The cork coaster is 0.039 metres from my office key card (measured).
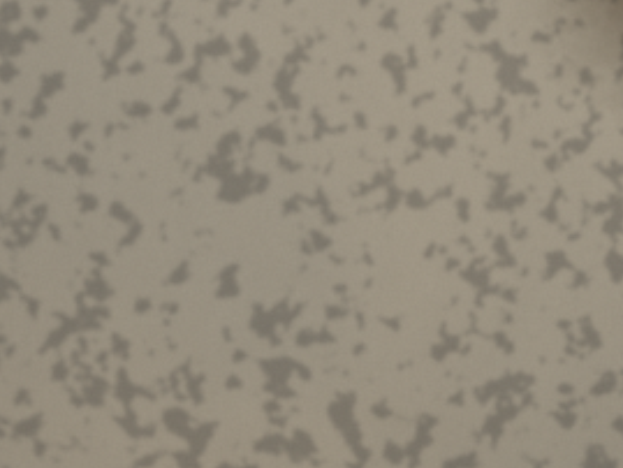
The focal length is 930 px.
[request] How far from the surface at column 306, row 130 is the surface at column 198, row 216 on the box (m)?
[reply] Approximately 0.021 metres.
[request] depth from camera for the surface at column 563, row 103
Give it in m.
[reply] Approximately 0.152 metres.
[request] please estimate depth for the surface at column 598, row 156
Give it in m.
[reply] Approximately 0.154 metres.
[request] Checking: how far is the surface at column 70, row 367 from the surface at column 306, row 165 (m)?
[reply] Approximately 0.047 metres.
